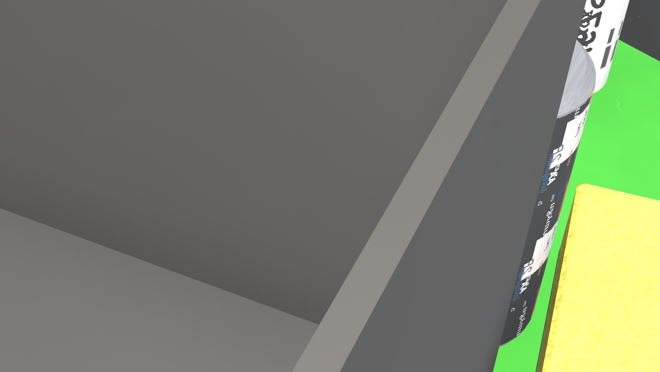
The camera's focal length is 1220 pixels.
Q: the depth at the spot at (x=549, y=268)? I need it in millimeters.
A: Close to 514 mm.
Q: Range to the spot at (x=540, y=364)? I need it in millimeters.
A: I'd estimate 445 mm.
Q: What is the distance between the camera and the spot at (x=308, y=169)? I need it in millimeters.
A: Roughly 429 mm.
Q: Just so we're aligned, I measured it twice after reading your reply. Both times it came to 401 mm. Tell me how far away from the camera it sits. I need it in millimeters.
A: Using the given value, 401 mm.
